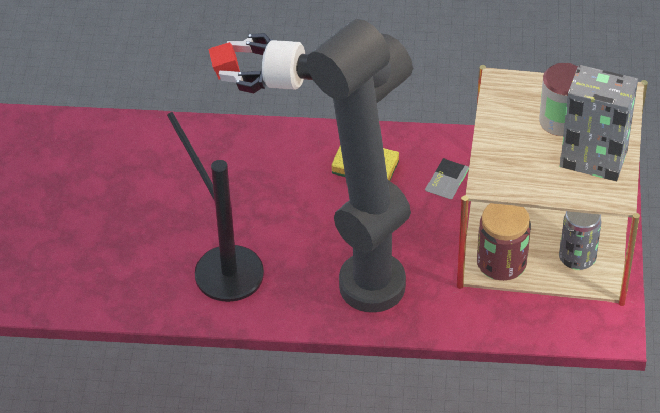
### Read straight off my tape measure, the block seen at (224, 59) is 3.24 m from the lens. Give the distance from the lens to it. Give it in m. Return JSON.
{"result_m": 3.24}

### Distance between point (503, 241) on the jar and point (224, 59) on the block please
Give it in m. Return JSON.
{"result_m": 0.57}

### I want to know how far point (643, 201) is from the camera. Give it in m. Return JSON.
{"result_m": 4.37}

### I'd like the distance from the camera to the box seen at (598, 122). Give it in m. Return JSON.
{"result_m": 3.11}

